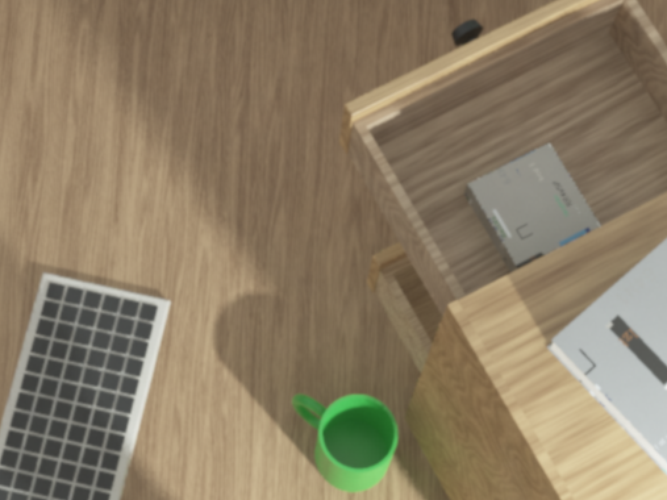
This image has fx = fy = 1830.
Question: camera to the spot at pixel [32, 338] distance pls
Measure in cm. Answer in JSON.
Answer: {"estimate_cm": 179}

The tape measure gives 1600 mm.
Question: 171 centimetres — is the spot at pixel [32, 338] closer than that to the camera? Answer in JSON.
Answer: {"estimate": true}

